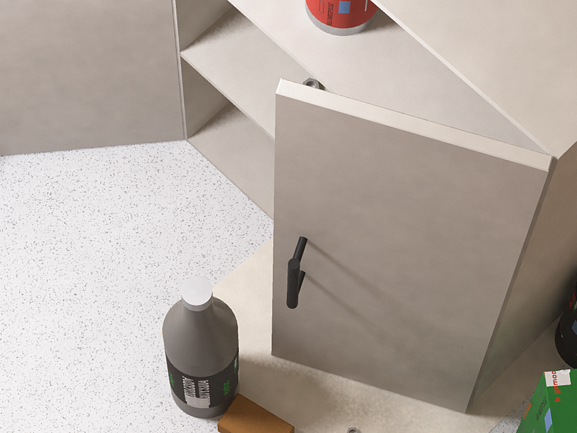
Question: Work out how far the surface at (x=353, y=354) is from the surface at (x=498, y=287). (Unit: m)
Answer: 0.33 meters

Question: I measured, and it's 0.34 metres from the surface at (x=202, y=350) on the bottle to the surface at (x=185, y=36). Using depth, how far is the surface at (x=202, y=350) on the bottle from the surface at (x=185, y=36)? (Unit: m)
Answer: 0.34 meters

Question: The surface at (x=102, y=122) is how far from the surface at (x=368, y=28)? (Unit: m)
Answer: 0.49 meters

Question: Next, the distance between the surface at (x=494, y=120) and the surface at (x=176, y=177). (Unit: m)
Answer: 0.57 meters

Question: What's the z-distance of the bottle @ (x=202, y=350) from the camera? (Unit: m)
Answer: 1.93 meters

